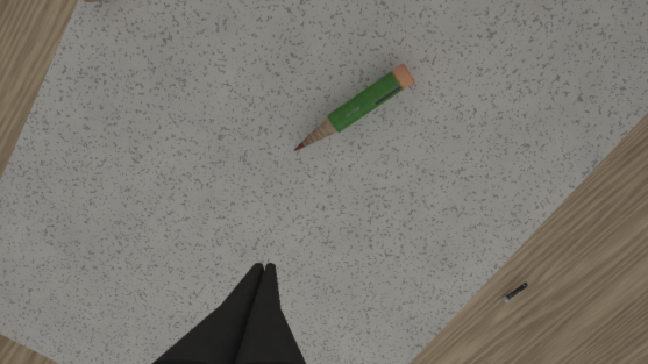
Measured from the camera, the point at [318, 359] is 15.5 inches away.
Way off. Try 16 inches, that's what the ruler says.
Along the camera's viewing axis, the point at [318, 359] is 16 inches out.
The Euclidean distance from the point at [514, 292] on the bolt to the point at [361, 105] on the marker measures 7.7 inches.
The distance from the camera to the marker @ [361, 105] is 12.2 inches.
